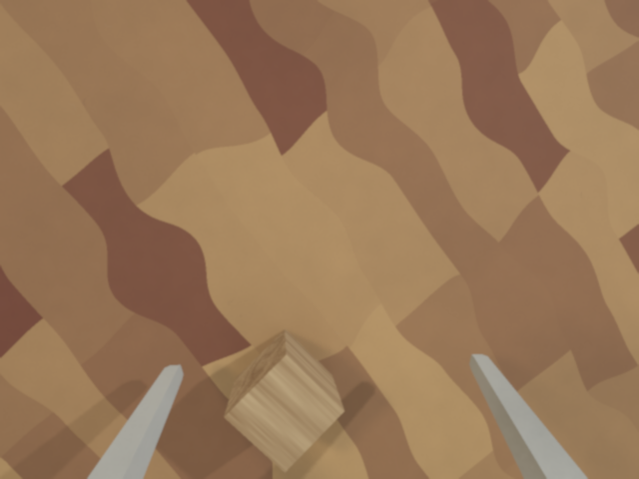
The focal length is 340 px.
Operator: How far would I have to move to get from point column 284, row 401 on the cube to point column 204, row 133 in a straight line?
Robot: 10.8 cm
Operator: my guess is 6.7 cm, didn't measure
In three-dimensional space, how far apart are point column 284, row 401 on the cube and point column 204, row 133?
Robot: 10.8 cm
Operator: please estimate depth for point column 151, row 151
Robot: 13.6 cm
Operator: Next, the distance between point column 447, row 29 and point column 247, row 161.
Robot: 10.6 cm
